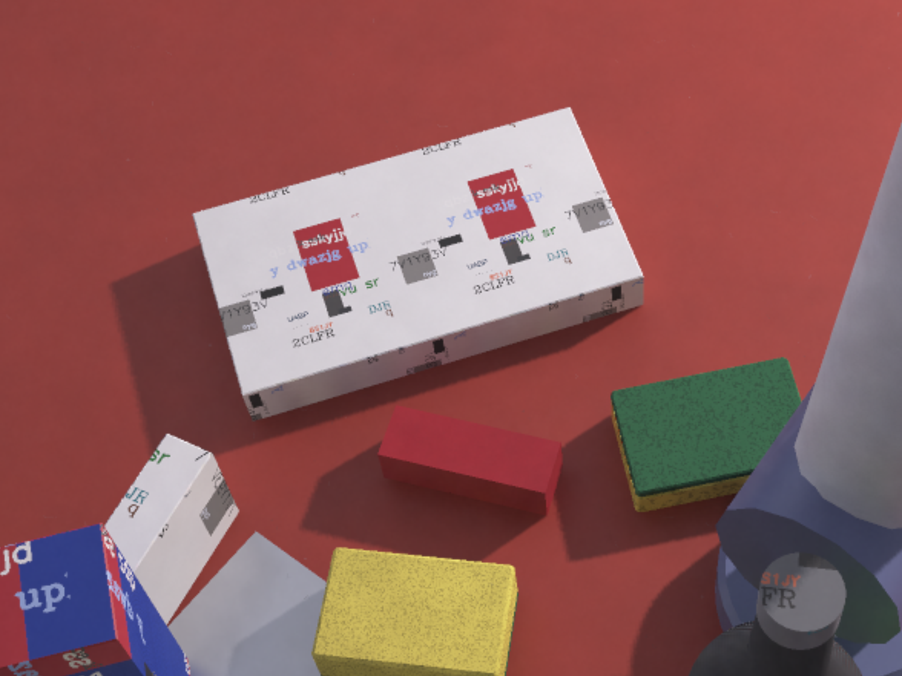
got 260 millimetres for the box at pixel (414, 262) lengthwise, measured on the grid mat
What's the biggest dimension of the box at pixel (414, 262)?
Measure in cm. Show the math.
Actual size ≈ 26.0 cm, as given
There's nothing to calculate: the length is 26.0 cm.
